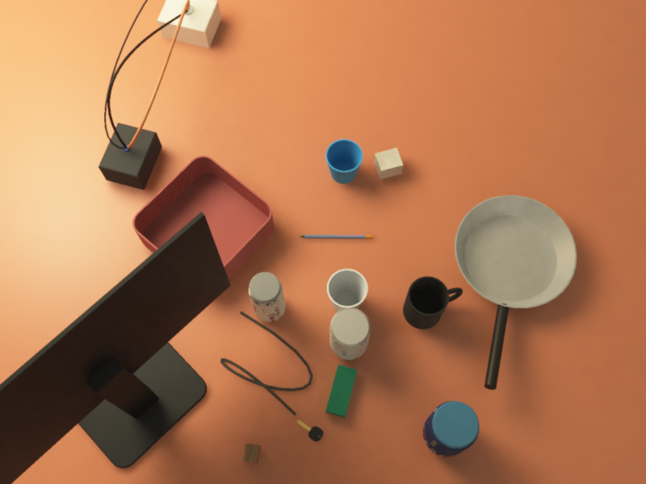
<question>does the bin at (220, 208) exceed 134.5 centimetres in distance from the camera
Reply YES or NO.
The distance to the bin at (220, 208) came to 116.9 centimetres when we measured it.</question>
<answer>NO</answer>
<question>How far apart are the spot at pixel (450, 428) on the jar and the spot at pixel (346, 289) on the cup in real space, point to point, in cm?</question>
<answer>26.4 centimetres</answer>
